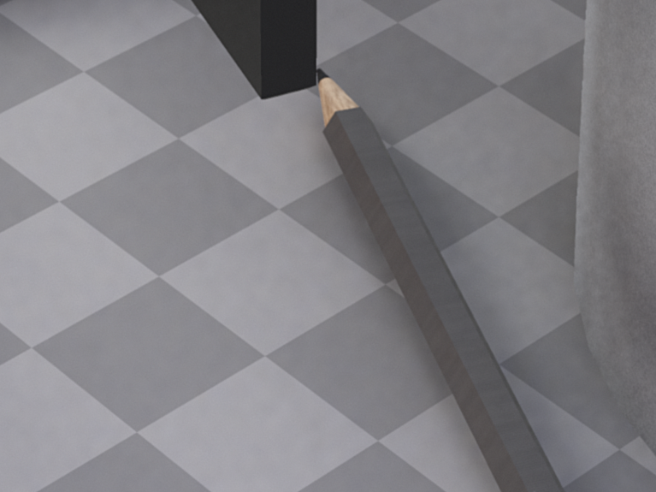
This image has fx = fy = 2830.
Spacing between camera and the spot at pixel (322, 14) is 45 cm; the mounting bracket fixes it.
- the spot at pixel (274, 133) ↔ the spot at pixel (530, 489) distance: 9 cm
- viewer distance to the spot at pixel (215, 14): 31.5 cm
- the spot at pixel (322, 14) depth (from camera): 45 cm
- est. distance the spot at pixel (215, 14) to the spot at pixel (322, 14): 13.6 cm
